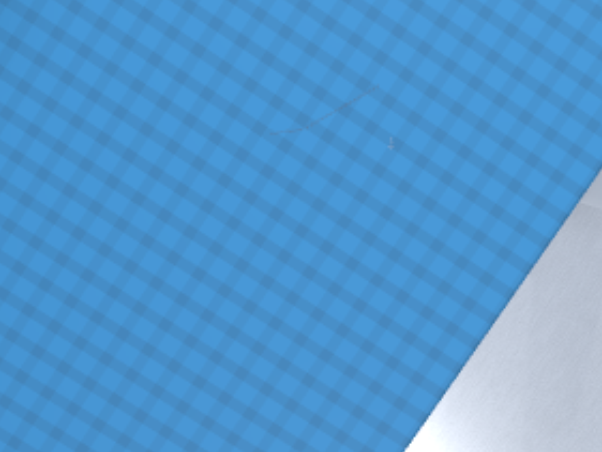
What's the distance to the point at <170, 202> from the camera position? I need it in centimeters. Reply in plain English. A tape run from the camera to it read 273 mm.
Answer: The camera sees the point at <170, 202> at a depth of 27.3 cm.
